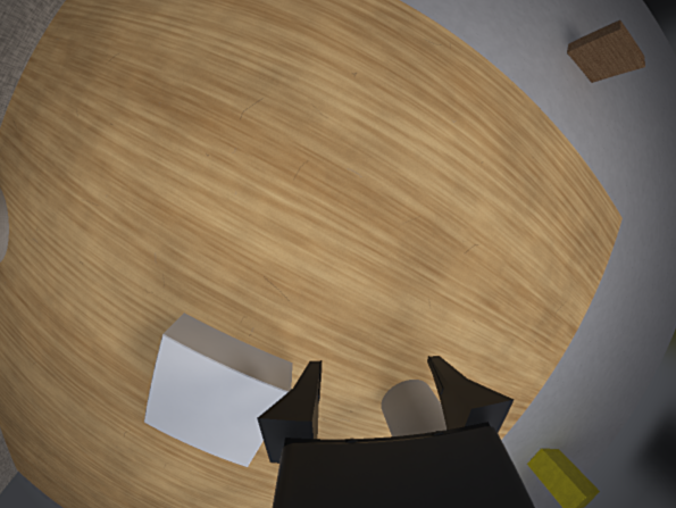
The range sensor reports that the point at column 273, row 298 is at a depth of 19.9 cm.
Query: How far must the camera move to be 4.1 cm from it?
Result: It works out to 15.8 cm.
